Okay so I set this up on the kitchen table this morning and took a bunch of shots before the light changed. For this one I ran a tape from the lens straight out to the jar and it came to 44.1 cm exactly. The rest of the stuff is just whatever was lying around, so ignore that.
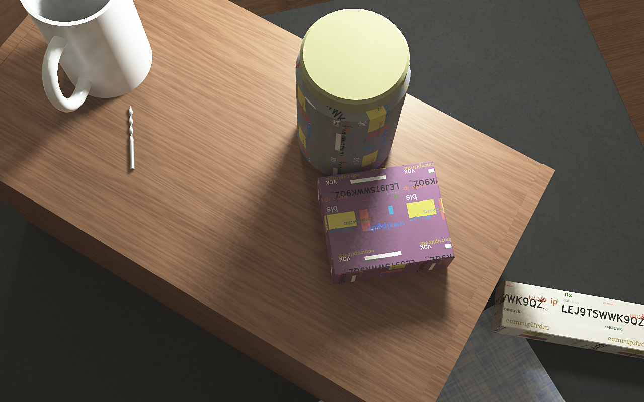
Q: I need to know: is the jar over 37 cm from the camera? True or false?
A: true
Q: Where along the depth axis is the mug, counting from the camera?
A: ~50.6 cm
